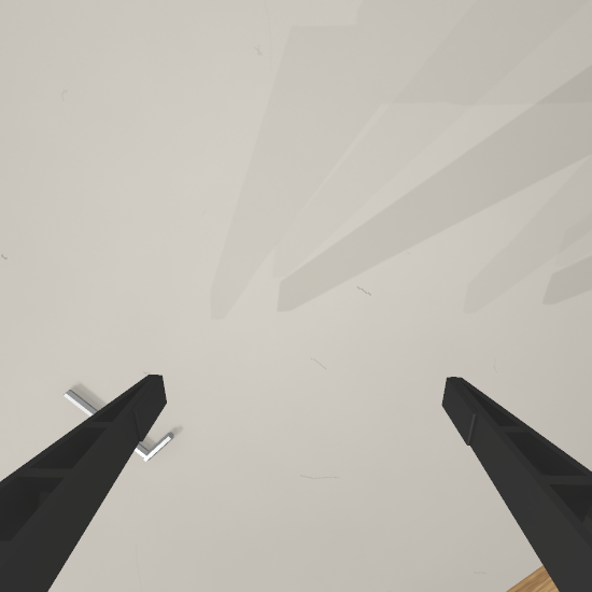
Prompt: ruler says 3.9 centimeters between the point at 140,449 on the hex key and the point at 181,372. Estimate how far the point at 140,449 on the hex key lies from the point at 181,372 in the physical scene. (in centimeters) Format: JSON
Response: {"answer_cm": 3.9}

